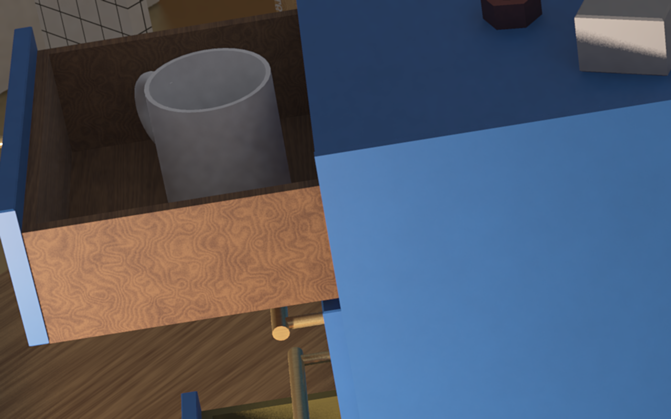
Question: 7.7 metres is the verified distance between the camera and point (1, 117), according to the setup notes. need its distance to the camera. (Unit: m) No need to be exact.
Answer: 7.7 metres

